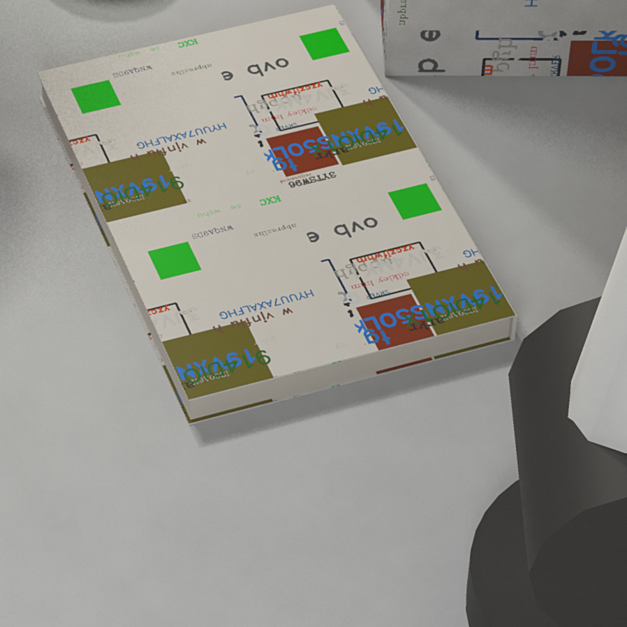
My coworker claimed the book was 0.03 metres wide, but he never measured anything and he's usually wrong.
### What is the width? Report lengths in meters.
~0.16 metres

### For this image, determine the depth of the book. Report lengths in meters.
~1.36 metres

